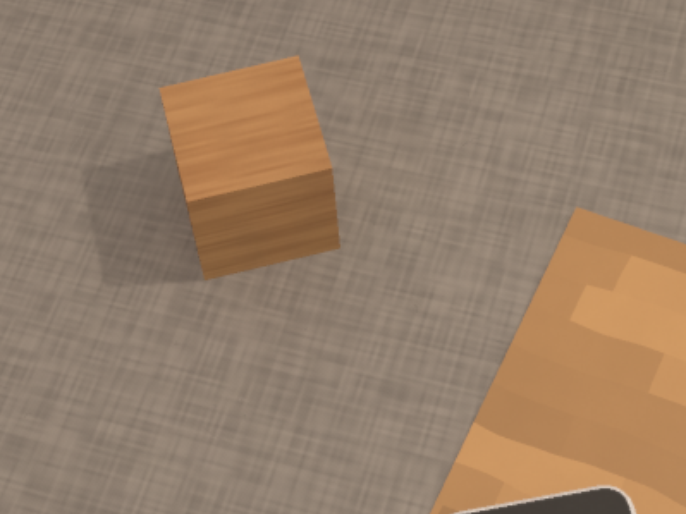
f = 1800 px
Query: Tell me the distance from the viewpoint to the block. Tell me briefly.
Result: Relative to the camera, the block sits at a depth of 71.2 centimetres.
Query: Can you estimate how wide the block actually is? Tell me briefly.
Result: The width of the block is 5.9 centimetres.
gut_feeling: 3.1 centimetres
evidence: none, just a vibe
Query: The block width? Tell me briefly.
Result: The span of the block from edge to edge is 5.9 centimetres.
